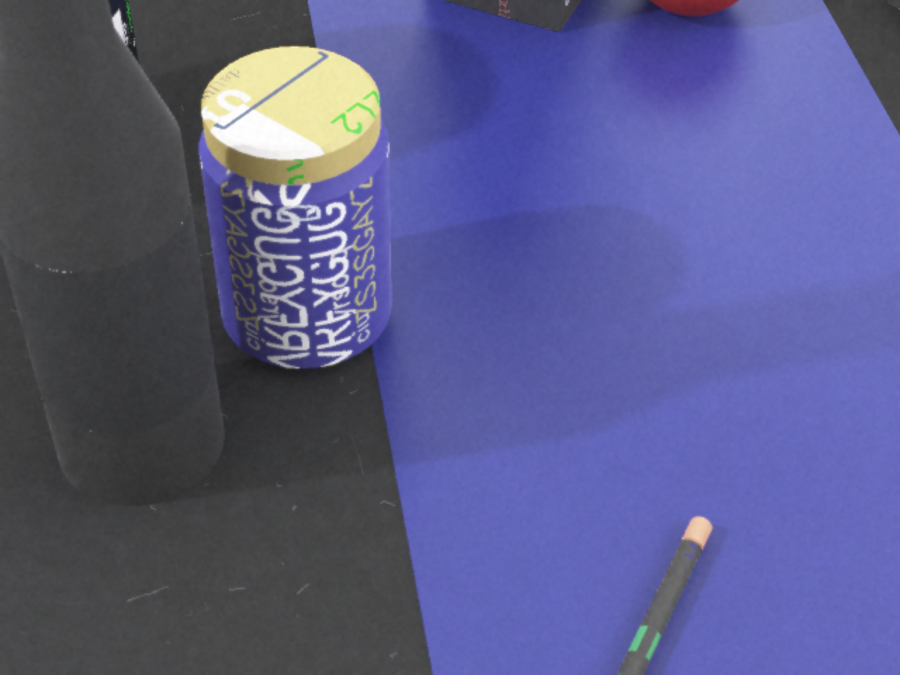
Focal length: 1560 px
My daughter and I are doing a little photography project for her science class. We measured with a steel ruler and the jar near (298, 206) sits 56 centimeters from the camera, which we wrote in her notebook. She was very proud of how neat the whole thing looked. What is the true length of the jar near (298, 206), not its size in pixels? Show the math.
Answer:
Distance from the camera = 56.0 cm (from the question)
Opposite edges: (292, 46), (298, 367)
Size in the image = √((298 − 292)² + (367 − 46)²) = 321 px
Physical size = distance from the camera × size in the image ÷ focal length = 56.0 × 321 ÷ 1560 = 11.5 cm
